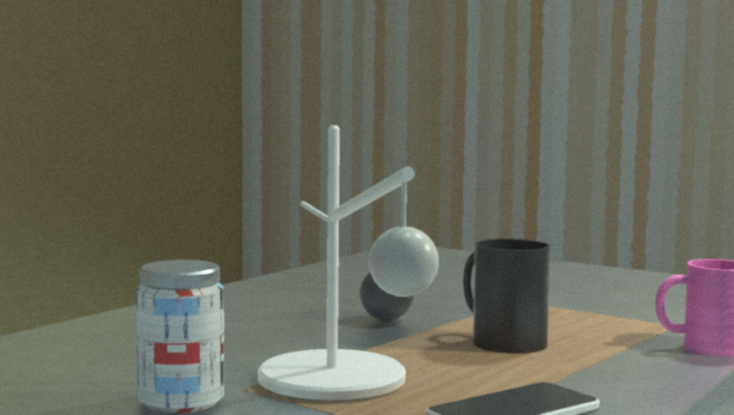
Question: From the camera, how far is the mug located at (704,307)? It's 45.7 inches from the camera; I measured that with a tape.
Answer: Depth: 45.7 inches.

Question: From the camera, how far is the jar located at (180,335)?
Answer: That's 36.5 inches.

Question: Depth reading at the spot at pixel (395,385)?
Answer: 39.6 inches.

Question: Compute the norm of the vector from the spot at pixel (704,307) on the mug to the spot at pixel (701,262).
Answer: Straight line: 2.7 inches.

